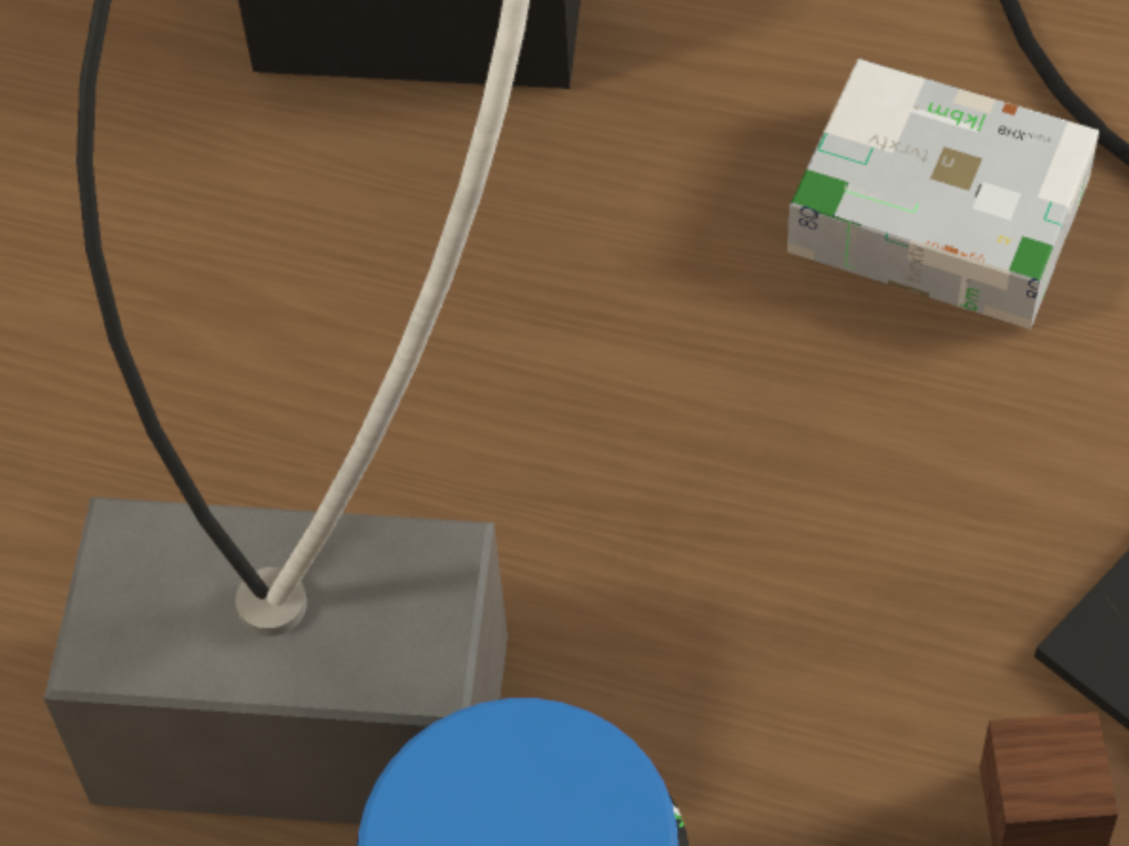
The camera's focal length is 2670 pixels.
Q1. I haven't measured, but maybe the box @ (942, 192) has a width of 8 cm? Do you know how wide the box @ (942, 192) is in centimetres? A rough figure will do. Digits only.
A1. 9

